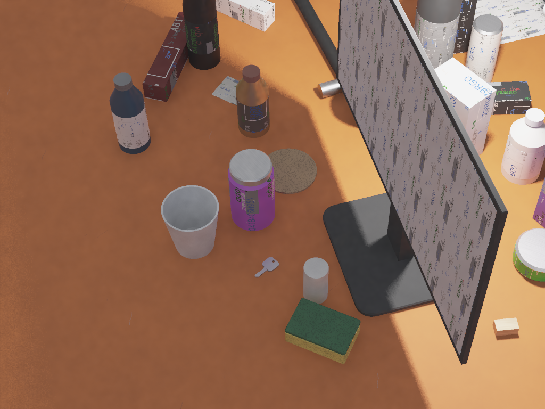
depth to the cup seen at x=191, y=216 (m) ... 1.68
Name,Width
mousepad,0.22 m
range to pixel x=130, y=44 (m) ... 1.96
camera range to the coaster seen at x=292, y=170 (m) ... 1.76
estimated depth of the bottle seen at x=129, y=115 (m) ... 1.72
